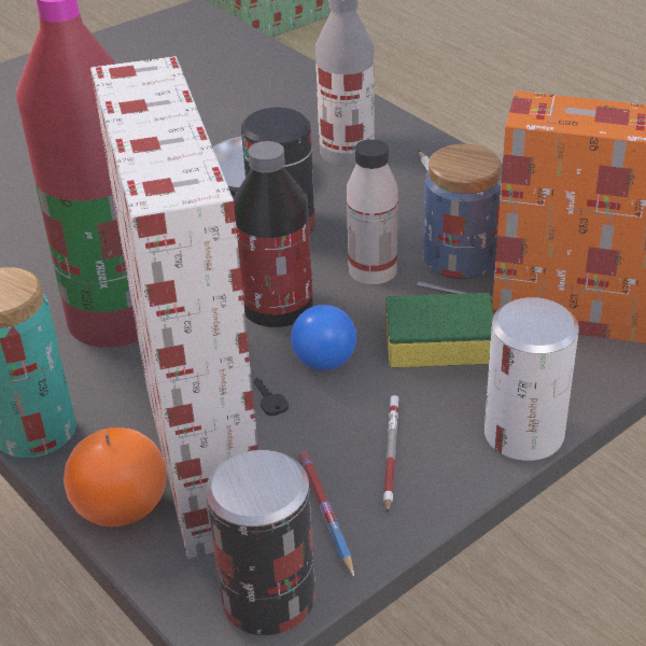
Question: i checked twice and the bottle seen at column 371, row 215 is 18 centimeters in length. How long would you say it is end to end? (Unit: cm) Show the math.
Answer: Real span = 18.0 cm, as given
Answer: 18.0 cm
